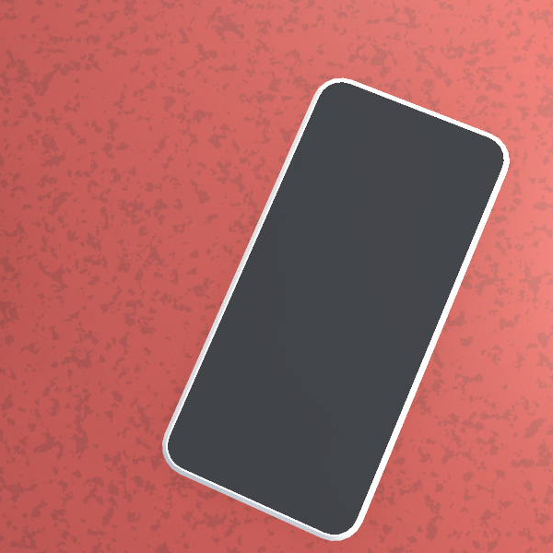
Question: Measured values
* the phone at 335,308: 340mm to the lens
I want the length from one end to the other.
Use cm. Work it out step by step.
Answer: Distance = 34.0 cm (your figure)
Edges: (251, 506), (417, 106)
Size in pixels = √((417 − 251)² + (506 − 106)²) = 433 px
Focal length ≈ 1030 px
Physical size = distance × size in pixels / focal length = 34.0 × 433 / 1030 = 14.3 cm
